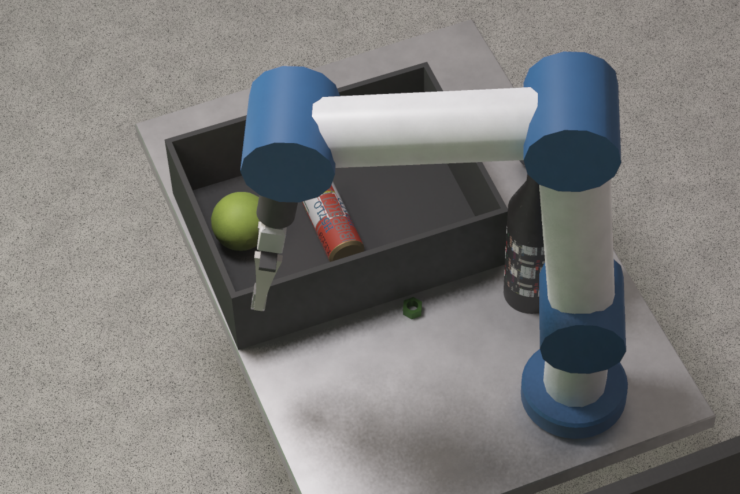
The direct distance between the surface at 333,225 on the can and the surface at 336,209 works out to 0.03 m.
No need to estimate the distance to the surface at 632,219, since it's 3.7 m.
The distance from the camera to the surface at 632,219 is 3.7 m.
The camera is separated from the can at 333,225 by 2.79 m.
